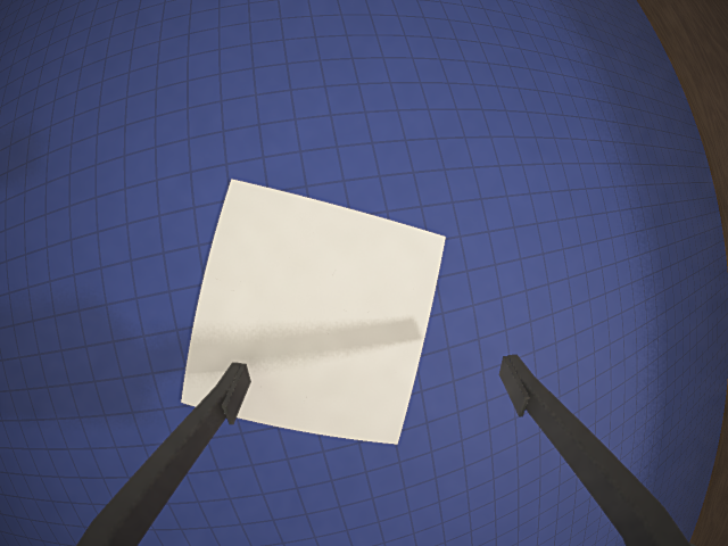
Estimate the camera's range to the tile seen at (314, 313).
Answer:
Roughly 5.9 inches.
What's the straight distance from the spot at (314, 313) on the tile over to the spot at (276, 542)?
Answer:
Roughly 5.1 inches.
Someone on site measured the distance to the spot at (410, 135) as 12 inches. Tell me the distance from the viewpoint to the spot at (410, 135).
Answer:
12 inches.
